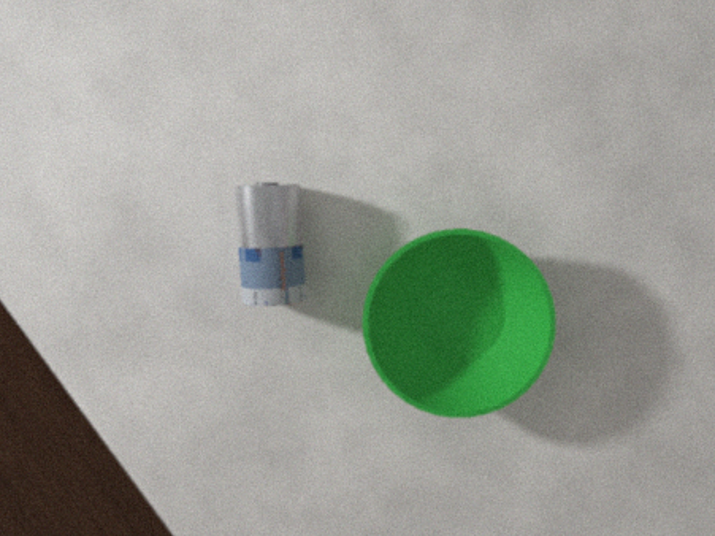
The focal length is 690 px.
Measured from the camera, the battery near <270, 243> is 14in away.
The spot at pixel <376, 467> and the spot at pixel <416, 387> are 2.5in apart.
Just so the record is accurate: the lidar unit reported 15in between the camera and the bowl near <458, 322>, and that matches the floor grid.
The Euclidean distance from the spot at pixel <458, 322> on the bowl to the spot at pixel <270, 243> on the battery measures 4.4in.
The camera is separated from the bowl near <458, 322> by 15in.
